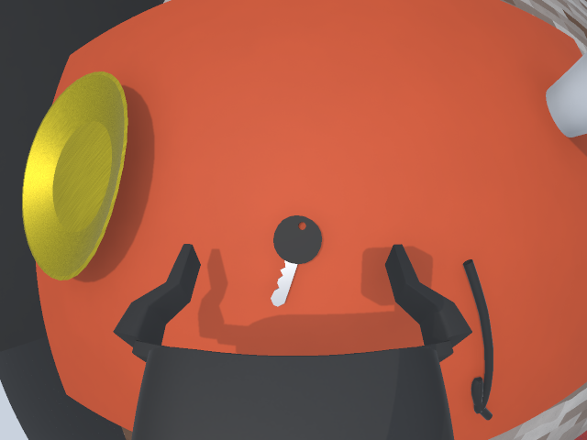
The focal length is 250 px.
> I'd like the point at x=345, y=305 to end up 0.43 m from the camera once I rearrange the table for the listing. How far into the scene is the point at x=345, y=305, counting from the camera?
0.124 m
